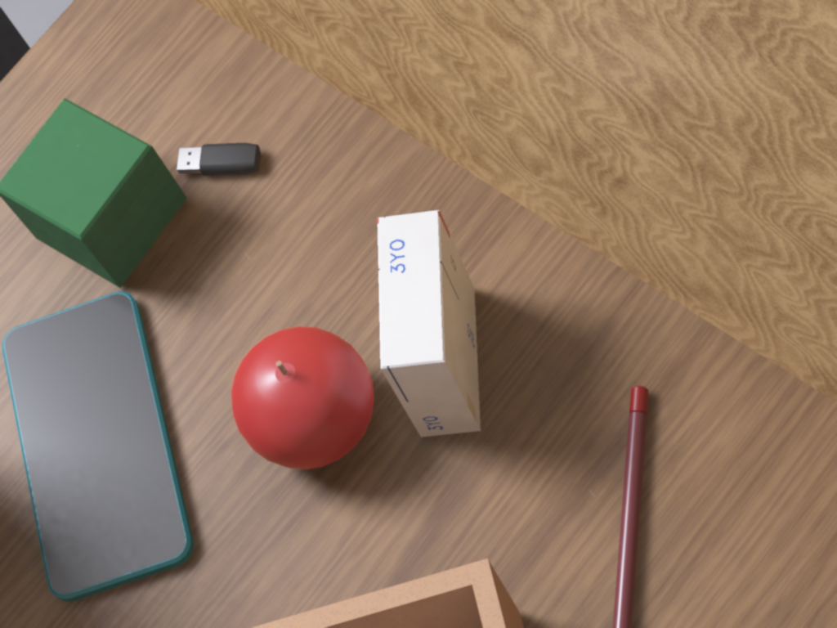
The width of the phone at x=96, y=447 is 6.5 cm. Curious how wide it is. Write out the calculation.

Actual size: about 6.5 cm (given)
There's nothing to calculate: the width is 6.5 cm.
